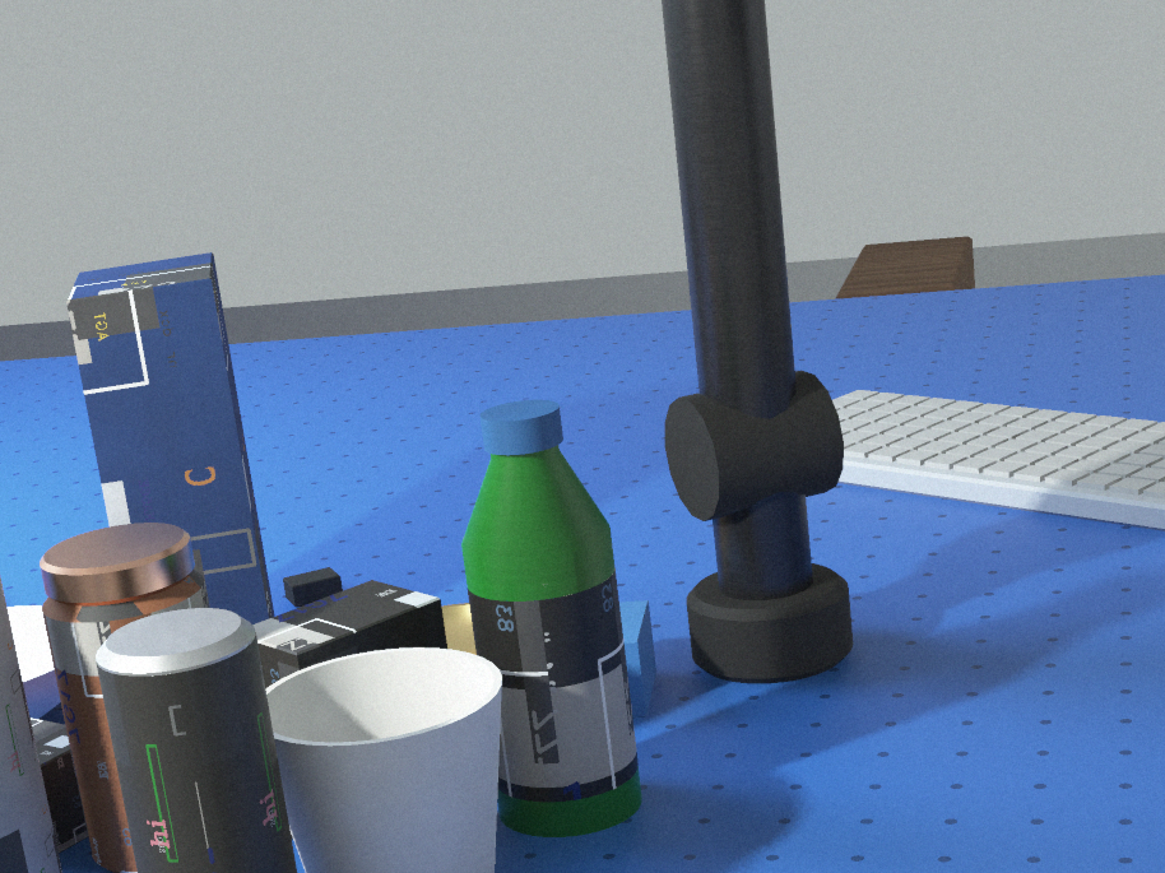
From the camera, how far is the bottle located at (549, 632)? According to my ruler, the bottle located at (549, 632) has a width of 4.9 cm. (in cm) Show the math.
True size ~ 4.9 cm (from the question)
Edge pixels: (473, 628), (619, 609)
Size in the image = sqrt((619 - 473)**2 + (628 - 609)**2) = 147 px
Focal length ~ 2170 px
Distance from the camera = focal length * true size / size in the image = 2170 * 4.9 / 147 = 72.3 cm
